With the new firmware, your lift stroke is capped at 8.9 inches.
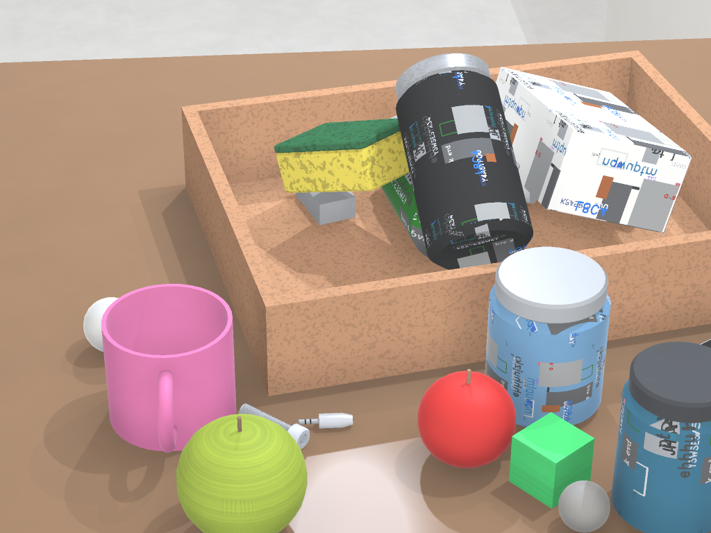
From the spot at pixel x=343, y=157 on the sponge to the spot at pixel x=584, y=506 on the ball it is 14.3 inches.
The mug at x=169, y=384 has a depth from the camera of 43.4 inches.
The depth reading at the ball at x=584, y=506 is 42 inches.
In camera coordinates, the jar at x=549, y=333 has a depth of 44.2 inches.
